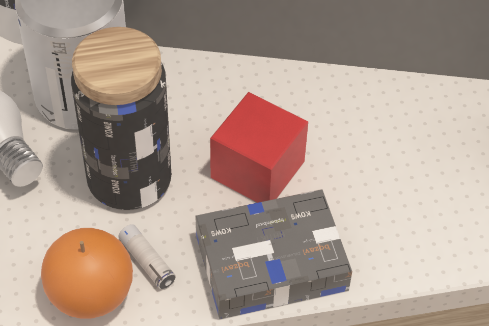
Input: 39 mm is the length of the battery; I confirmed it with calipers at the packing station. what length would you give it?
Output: 39 mm
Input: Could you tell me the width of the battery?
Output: 10 mm
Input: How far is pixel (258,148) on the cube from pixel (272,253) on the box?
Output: 55 mm
